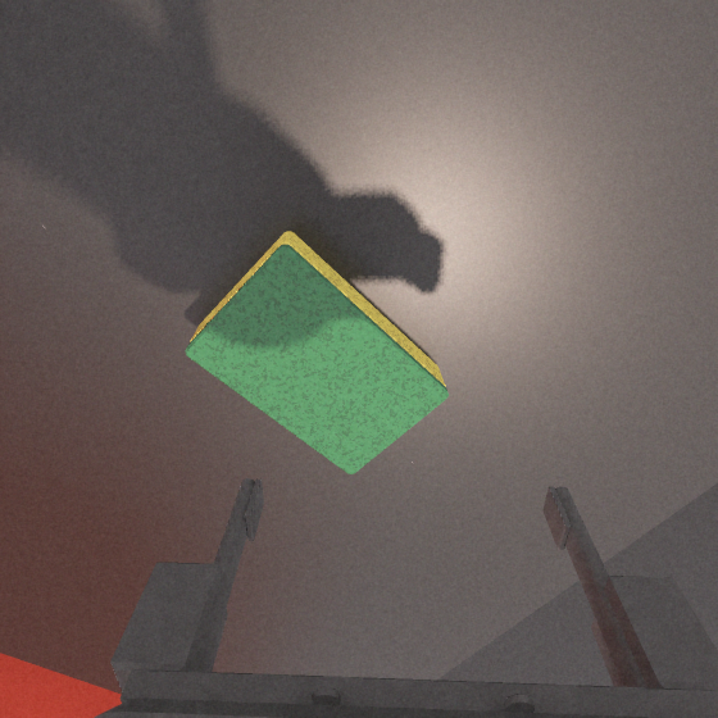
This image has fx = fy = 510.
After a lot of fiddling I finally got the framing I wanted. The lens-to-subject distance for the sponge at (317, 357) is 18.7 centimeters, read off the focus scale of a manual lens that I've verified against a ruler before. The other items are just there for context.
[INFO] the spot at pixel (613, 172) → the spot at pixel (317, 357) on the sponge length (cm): 12.7
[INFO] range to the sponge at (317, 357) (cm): 18.7
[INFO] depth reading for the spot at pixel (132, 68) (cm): 16.1
